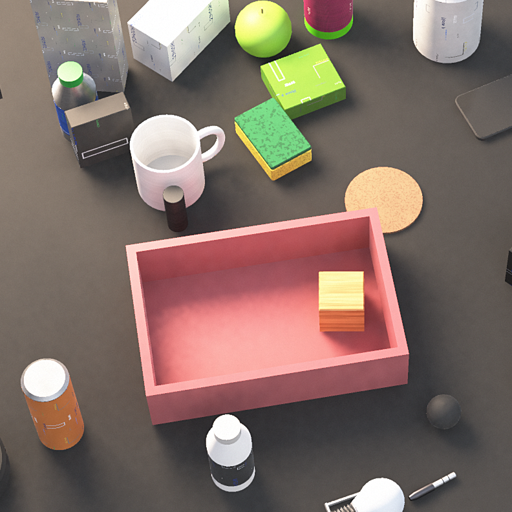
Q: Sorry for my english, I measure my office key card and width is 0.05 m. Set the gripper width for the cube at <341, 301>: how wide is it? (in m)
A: 0.05 m
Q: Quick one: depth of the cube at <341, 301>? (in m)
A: 2.15 m
